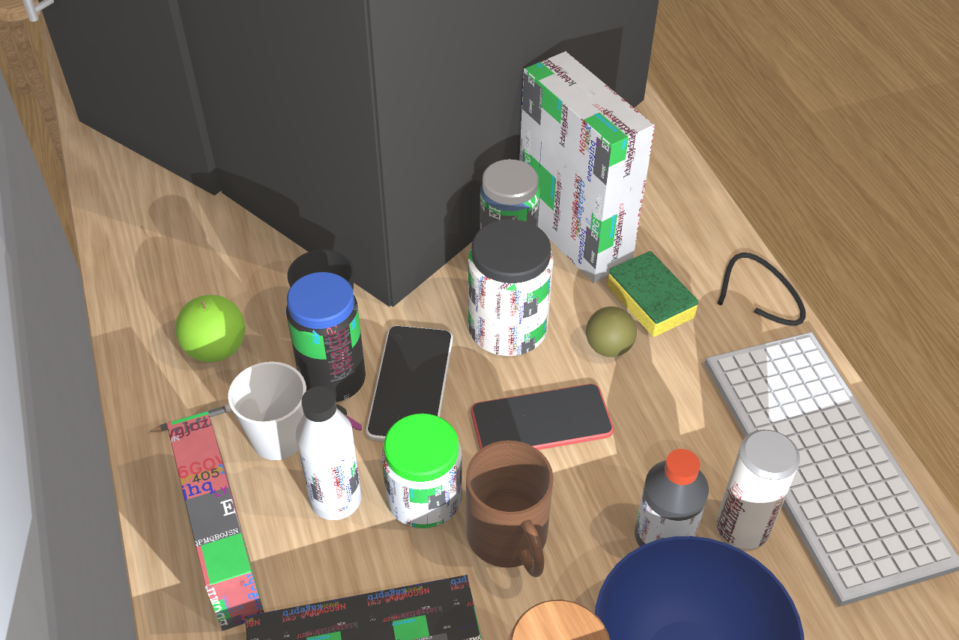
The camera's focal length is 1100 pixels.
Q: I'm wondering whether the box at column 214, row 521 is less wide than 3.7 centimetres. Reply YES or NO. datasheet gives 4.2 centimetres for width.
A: NO
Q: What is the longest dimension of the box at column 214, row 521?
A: approx. 20.2 centimetres
